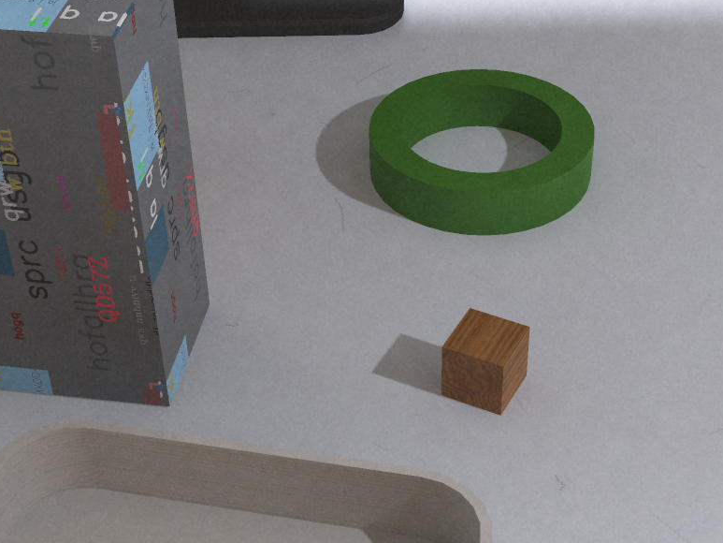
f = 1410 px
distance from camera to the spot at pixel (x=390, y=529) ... 496 mm.
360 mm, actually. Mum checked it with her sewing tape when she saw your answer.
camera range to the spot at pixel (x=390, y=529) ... 360 mm.
